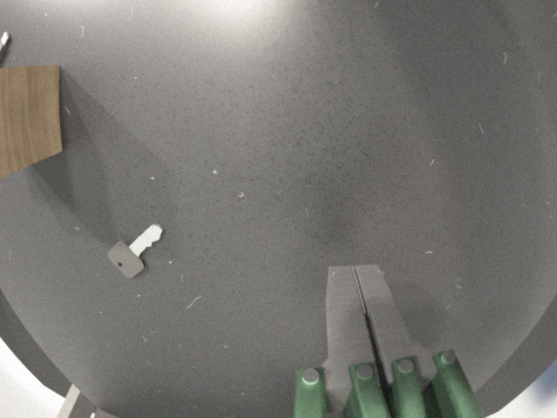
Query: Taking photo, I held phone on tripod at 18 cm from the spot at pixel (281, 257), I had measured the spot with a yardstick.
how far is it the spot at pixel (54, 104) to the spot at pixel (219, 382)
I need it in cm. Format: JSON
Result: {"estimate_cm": 34.1}
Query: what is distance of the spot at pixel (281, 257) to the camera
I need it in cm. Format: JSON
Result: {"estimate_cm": 18}
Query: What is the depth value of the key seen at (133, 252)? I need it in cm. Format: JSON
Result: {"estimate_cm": 18.2}
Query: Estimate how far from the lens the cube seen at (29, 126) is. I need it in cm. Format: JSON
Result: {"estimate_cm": 11.1}
